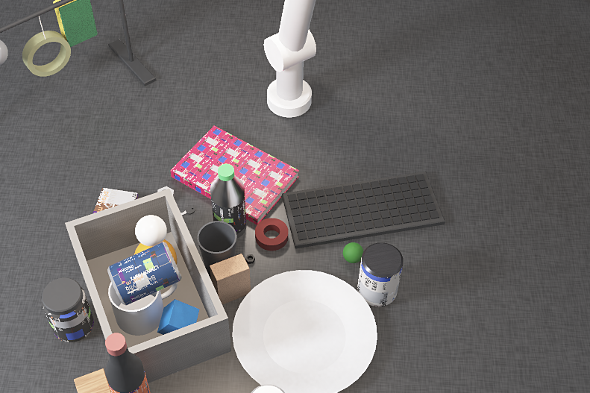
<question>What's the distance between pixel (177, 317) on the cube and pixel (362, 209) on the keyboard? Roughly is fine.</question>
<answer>That's roughly 0.4 m.</answer>
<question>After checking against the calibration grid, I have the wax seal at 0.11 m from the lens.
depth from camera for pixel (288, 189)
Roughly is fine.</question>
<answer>Estimated at 1.8 m.</answer>
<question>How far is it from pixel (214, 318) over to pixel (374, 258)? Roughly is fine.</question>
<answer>I'd say 0.3 m.</answer>
